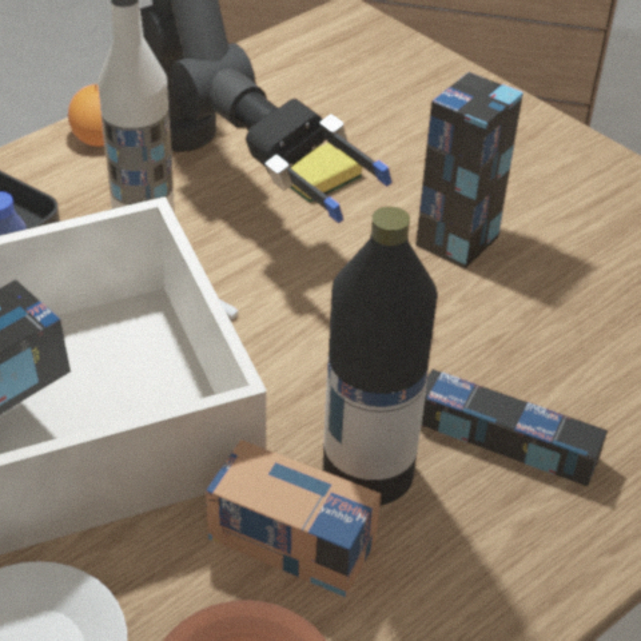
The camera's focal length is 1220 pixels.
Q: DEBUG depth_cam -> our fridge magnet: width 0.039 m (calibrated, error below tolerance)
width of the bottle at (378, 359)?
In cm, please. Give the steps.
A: Depth ~ 103.7 cm
Endpoints: (329, 348), (429, 361)
Apparent size = sqrt((429 - 329)**2 + (361 - 348)**2) = 101 px
True size = depth * apparent size / focal length = 103.7 * 101 / 1220 = 8.6 cm
